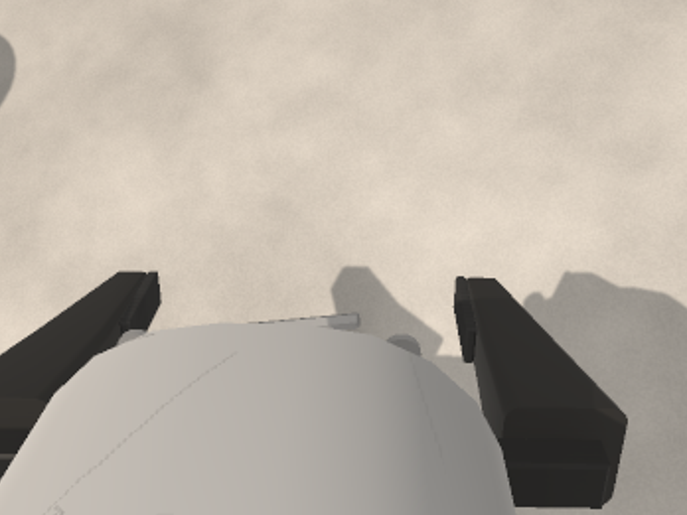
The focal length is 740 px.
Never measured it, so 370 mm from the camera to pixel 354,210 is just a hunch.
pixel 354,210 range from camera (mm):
224
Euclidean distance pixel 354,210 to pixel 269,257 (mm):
29
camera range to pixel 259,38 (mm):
261
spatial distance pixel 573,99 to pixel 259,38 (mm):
112
